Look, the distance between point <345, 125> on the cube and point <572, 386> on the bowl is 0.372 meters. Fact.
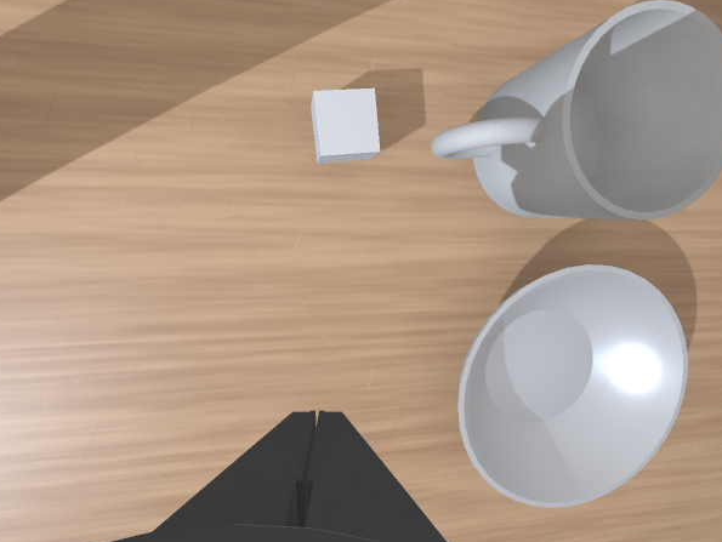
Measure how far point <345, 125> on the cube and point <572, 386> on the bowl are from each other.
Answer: 0.372 meters.
